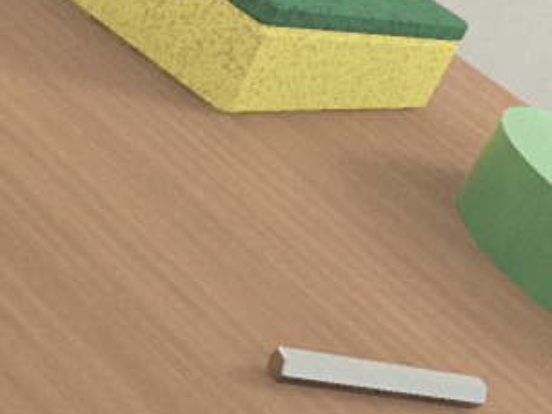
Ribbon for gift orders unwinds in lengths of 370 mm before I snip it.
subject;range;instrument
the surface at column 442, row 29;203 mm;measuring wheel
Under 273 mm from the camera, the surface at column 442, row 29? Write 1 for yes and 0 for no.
1
